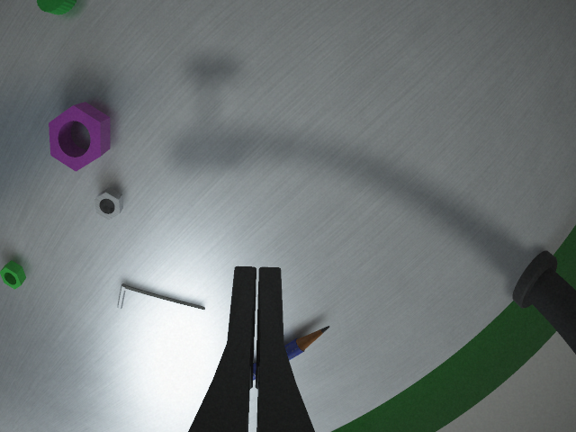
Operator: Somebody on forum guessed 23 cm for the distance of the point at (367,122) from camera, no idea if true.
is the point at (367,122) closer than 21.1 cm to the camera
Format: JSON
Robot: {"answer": true}
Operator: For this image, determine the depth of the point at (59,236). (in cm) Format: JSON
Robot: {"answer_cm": 16.2}
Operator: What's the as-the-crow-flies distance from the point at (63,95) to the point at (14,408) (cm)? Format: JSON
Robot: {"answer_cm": 48.2}
